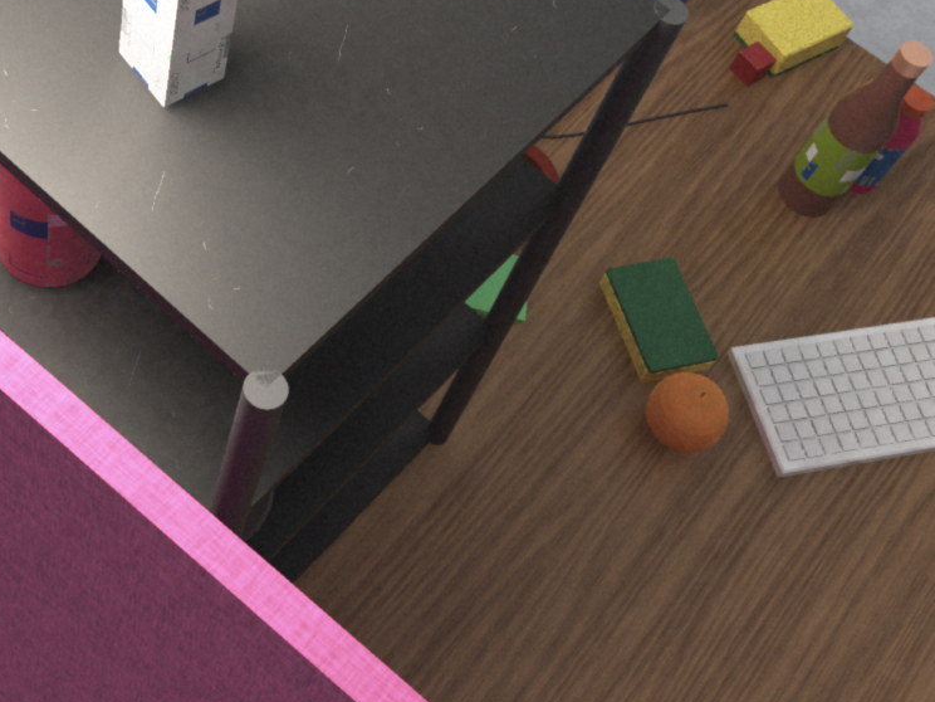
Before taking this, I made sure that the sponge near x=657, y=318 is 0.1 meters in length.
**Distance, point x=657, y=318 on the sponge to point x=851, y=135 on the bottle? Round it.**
Roughly 0.2 meters.

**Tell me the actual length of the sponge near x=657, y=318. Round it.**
0.1 meters.

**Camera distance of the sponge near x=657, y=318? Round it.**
Roughly 1.2 meters.

